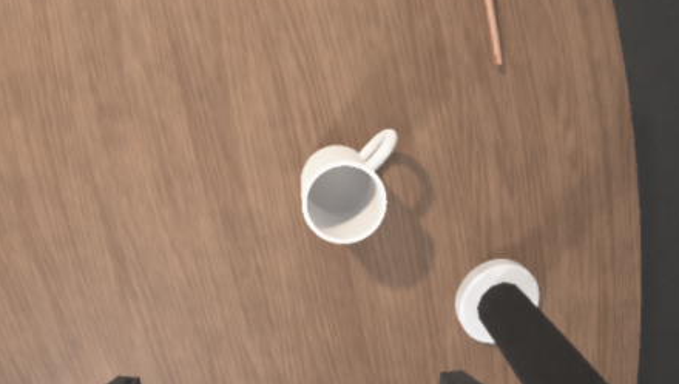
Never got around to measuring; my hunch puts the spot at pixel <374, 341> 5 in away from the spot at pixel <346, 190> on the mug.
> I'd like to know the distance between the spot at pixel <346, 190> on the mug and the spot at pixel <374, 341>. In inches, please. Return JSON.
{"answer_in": 7}
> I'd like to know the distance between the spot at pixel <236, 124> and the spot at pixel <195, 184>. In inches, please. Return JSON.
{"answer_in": 3}
